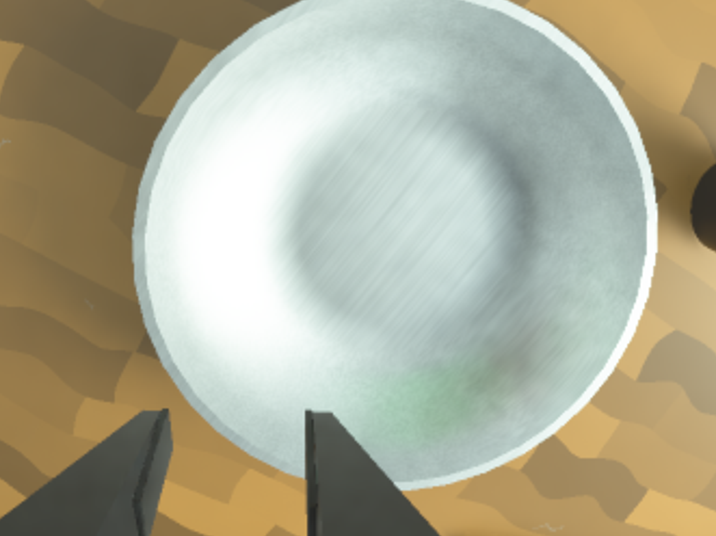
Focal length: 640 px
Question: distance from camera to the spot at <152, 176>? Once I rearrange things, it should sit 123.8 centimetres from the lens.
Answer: 13.5 centimetres

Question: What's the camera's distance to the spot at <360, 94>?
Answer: 15.9 centimetres

